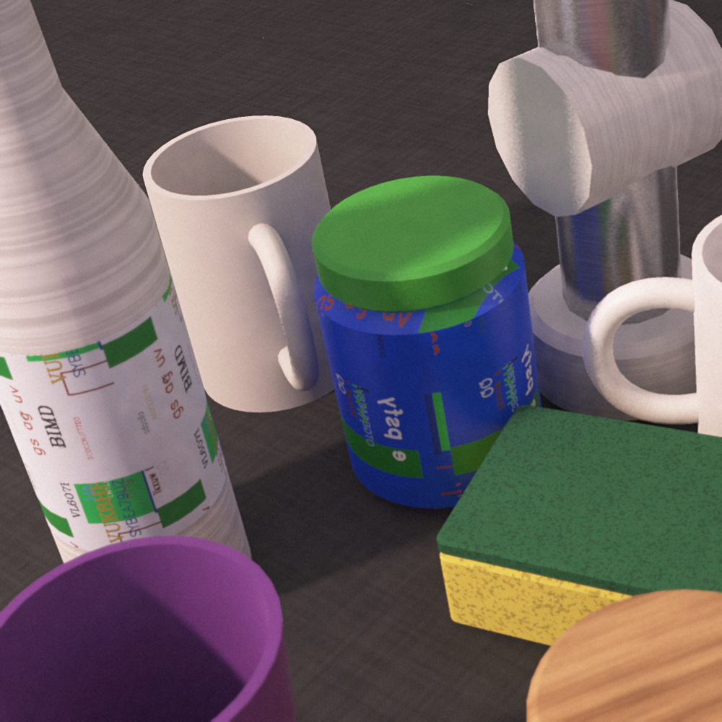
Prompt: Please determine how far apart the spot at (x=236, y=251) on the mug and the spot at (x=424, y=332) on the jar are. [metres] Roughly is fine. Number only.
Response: 0.1

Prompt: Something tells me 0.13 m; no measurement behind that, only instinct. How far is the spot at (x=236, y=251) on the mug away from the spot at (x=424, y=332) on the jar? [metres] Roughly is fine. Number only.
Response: 0.1

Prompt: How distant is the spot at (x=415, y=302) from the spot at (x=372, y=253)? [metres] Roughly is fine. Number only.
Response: 0.02

